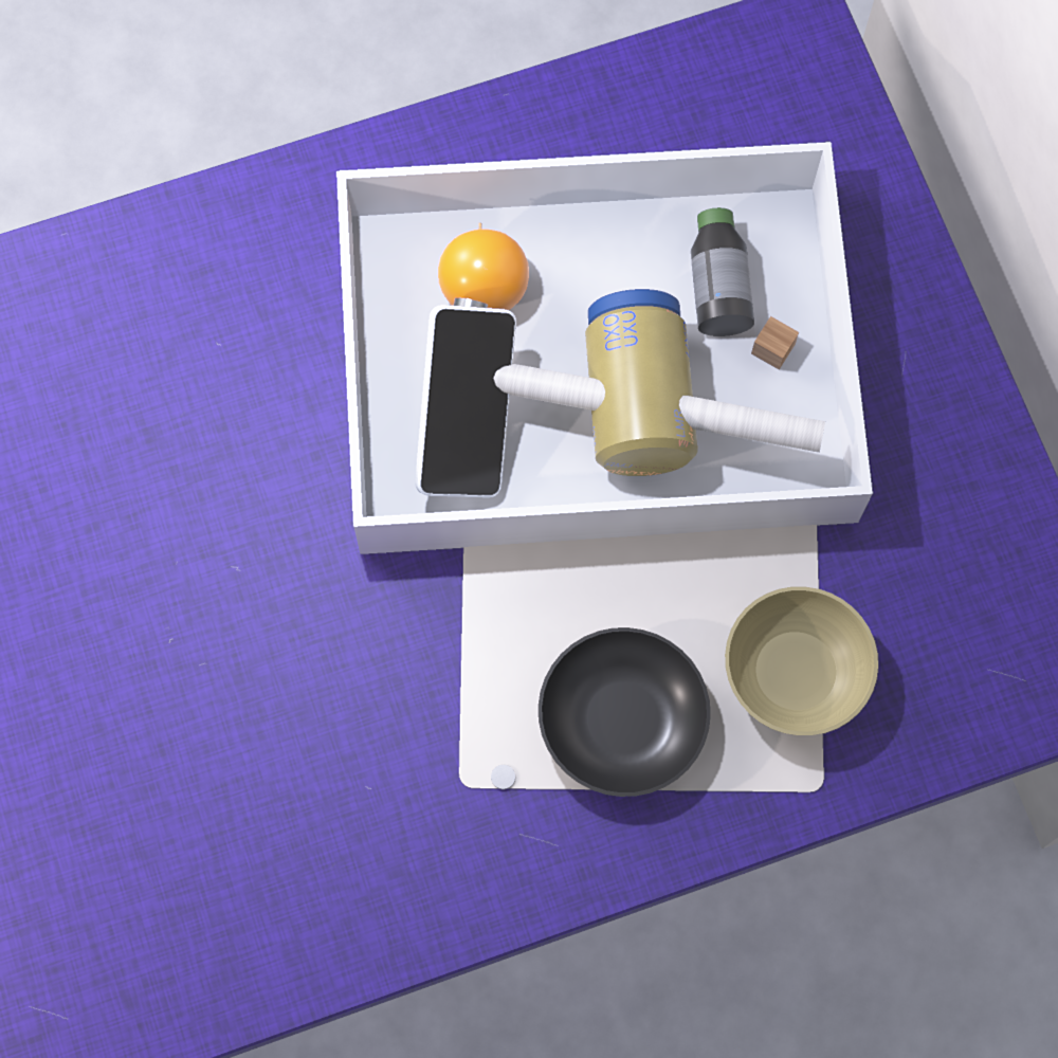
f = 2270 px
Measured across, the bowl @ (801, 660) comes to 0.1 m.
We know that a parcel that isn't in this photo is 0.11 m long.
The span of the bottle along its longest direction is 0.1 m.
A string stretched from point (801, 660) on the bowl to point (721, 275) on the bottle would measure 0.3 m.
